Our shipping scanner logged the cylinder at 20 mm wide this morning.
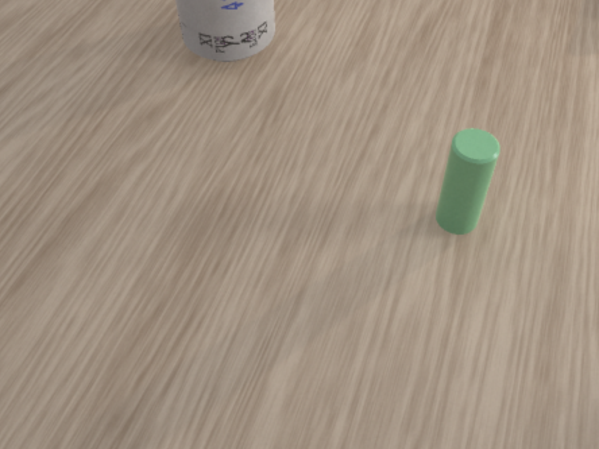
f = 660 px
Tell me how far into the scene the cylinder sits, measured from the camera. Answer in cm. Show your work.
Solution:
Actual span ≈ 2.0 cm (as stated)
Edge pixels: (444, 176), (488, 186)
Span in the image = √((488 − 444)² + (186 − 176)²) = 45 px
Depth = focal length × actual span / span in the image = 660 × 2.0 / 45 = 29.3 cm
